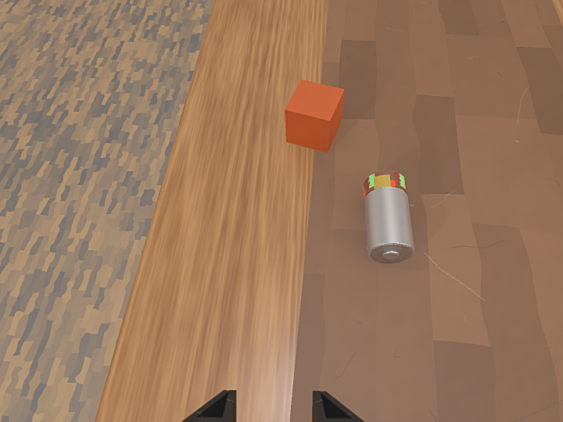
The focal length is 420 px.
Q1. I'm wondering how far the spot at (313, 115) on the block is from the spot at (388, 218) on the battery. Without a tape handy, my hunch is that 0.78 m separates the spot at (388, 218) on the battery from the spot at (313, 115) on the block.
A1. 0.086 m.

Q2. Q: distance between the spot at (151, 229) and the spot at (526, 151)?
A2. 0.26 m.

